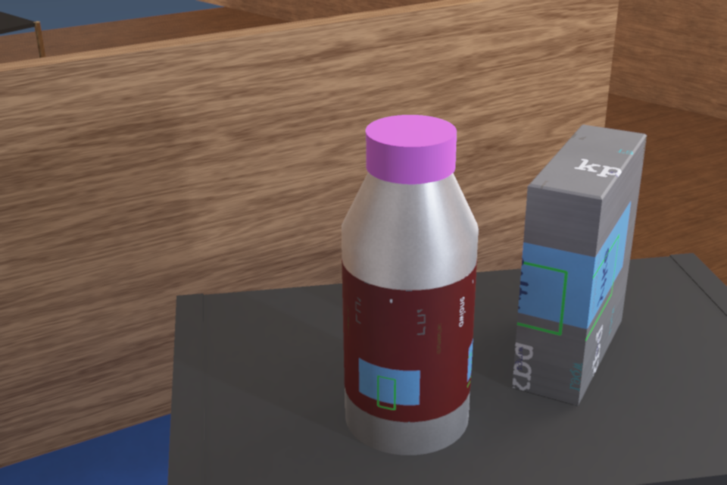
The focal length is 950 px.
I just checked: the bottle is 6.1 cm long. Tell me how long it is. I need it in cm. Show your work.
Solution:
Real size = 6.1 cm, as given
Answer: 6.1 cm
